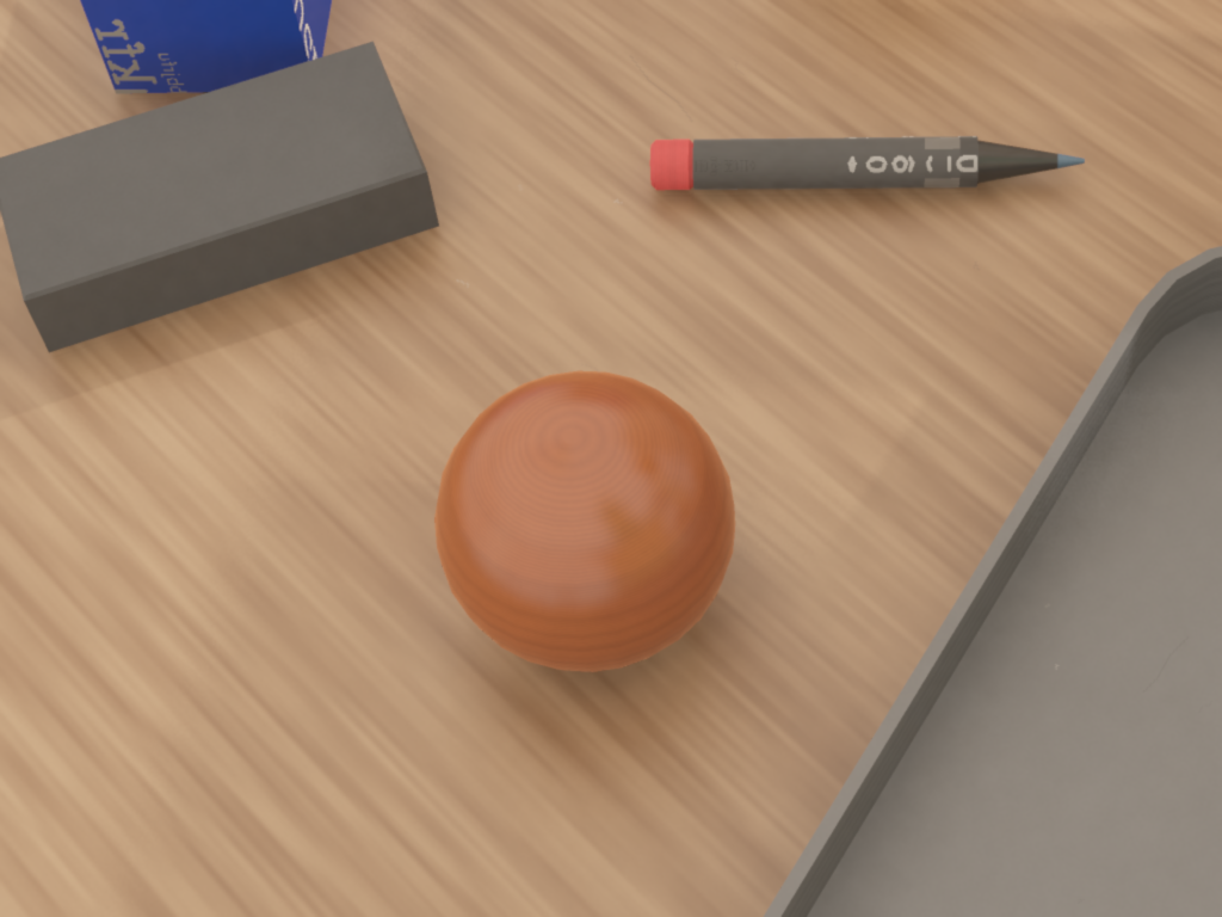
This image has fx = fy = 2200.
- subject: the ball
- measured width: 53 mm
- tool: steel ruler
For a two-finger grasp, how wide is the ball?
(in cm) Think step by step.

Physical size = 5.3 cm (your figure)
Answer: 5.3 cm
